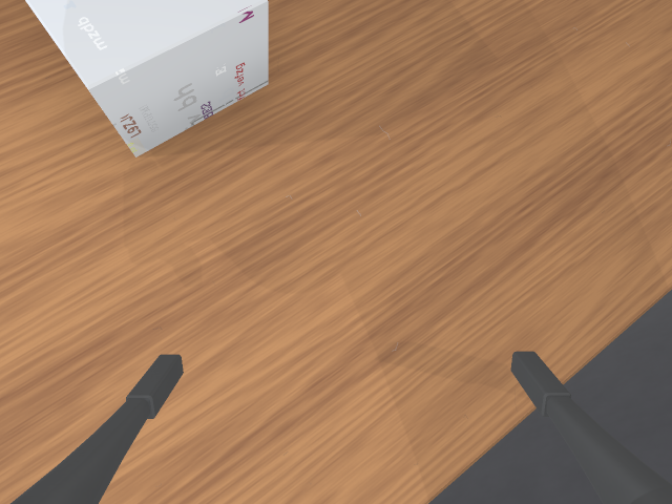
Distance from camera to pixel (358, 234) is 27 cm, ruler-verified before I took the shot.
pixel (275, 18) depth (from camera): 29.5 cm
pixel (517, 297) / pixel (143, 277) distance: 23.1 cm
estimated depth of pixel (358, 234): 27 cm
